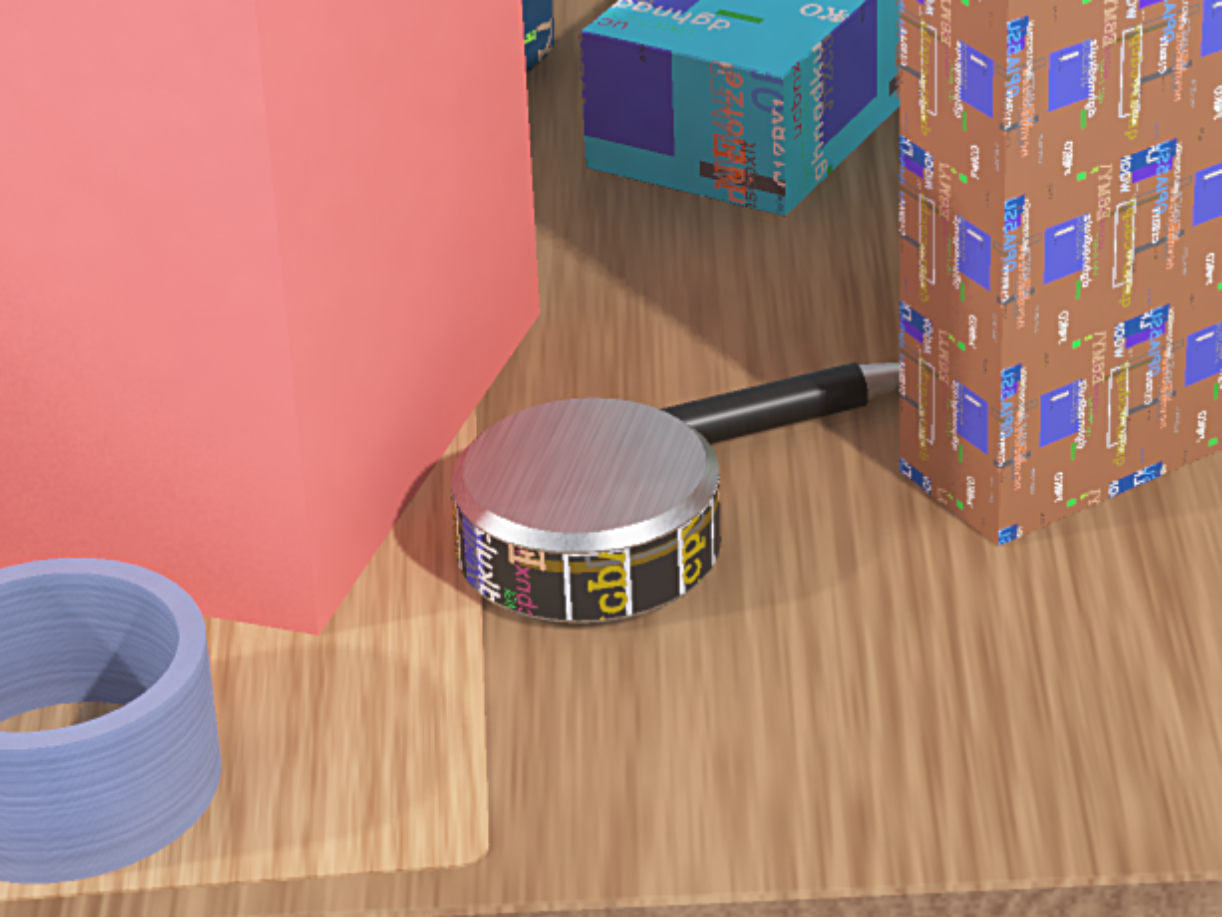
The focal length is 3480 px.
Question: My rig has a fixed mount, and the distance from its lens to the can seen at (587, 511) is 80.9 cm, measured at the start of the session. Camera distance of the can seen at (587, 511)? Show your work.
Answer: Depth = 80.9 cm (given)
There's nothing to calculate: the depth is 80.9 cm.
